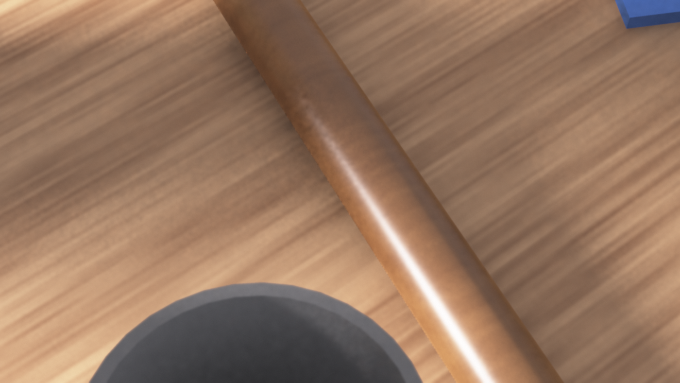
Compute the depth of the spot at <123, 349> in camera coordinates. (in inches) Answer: 9.5 in
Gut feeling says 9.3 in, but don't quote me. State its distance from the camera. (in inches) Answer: 9.5 in
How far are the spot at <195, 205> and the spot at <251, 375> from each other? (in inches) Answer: 5.2 in
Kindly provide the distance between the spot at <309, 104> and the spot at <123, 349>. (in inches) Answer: 6.4 in
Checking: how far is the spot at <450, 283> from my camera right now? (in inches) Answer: 13.8 in
